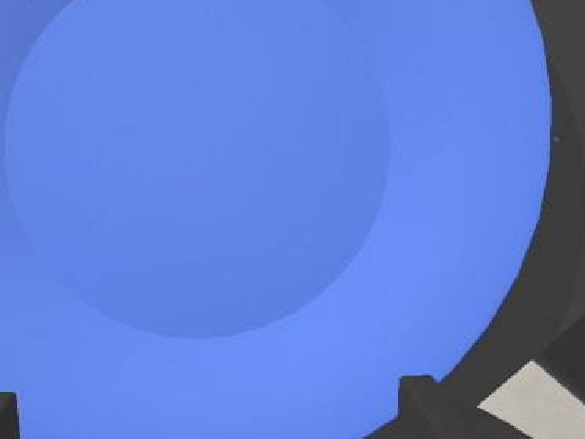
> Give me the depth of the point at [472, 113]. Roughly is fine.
About 9 inches.
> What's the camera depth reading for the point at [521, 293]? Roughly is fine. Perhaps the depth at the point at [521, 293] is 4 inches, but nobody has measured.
About 10 inches.
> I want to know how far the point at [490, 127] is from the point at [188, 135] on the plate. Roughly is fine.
About 4 inches.
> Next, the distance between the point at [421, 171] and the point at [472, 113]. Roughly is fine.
About 1 inch.
